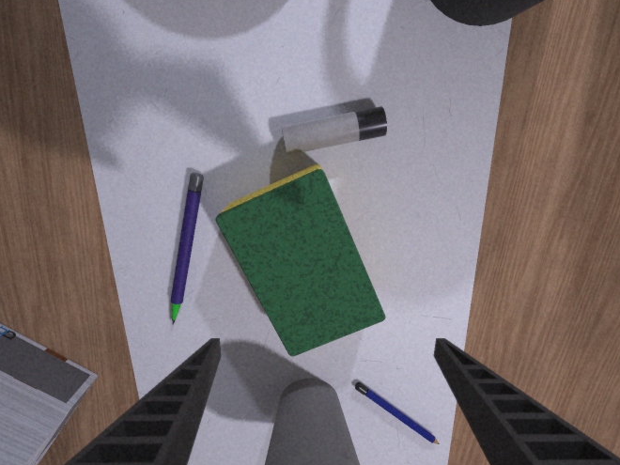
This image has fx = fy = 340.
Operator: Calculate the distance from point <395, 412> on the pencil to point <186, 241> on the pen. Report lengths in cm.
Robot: 22.5 cm.
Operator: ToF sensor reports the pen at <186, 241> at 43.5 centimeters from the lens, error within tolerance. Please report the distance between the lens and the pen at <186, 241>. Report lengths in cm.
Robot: 43.5 cm.
